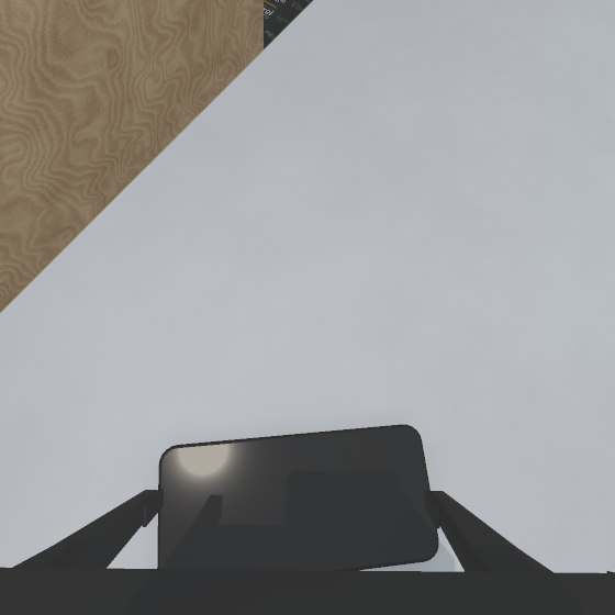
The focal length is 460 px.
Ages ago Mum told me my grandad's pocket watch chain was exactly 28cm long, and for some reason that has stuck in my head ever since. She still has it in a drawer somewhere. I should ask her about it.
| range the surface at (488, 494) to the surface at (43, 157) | 67cm |
